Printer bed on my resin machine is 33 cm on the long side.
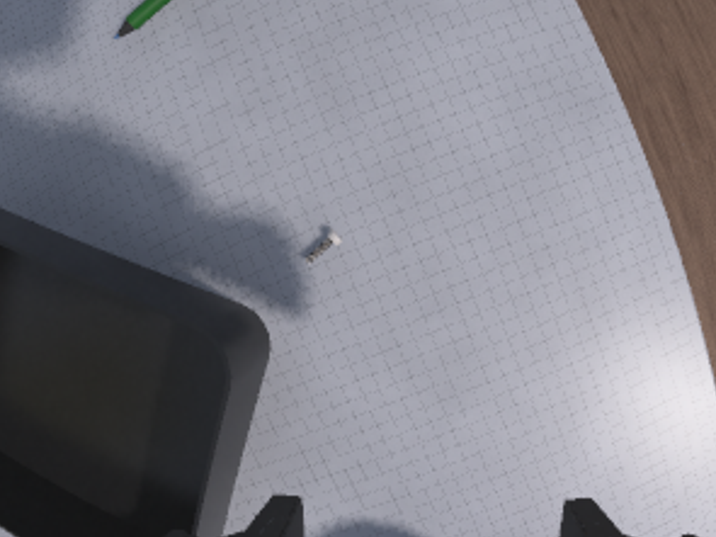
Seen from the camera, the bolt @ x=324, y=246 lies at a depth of 23.9 cm.
